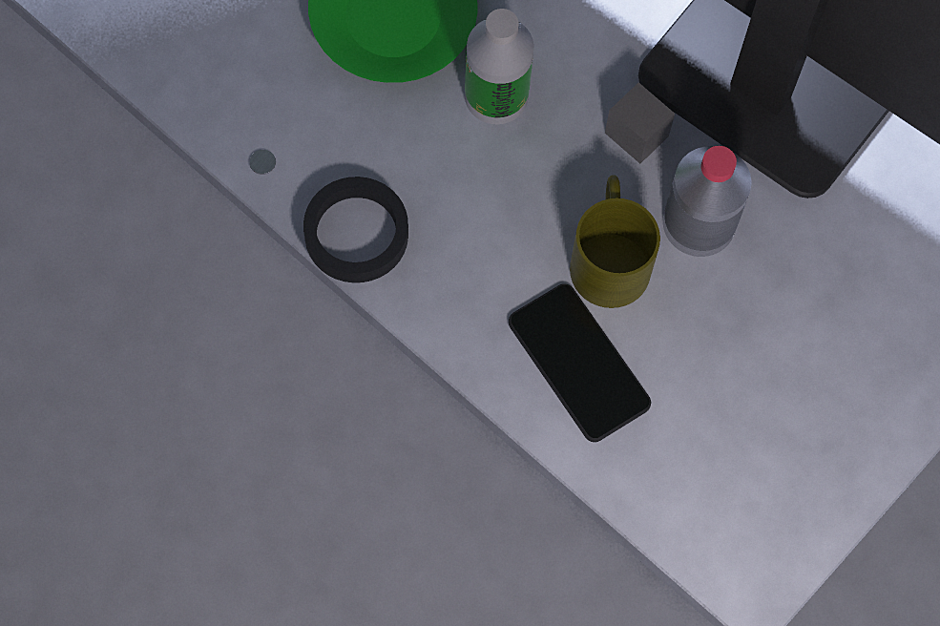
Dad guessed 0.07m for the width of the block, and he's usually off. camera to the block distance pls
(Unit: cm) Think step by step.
Physical span ≈ 5.8 cm
Endpoints: (616, 103), (662, 142)
Span in pixels = √((662 - 616)² + (142 - 103)²) = 60 px
Focal length ≈ 2070 px
Depth = focal length × physical span / span in pixels = 2070 × 5.8 / 60 = 200.1 cm
